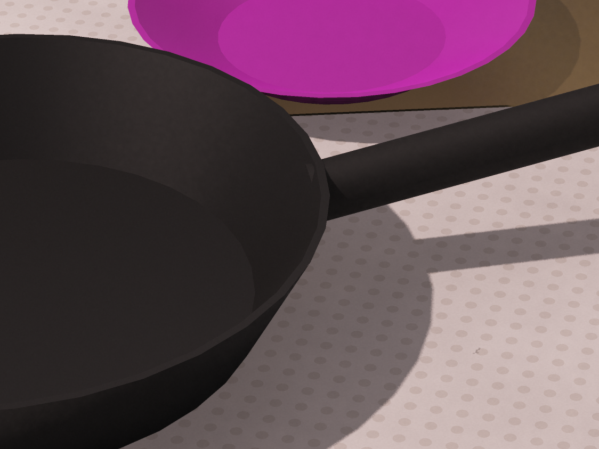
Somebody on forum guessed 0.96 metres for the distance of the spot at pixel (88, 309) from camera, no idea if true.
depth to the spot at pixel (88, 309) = 0.83 metres.
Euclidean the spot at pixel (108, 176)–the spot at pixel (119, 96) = 0.03 metres.
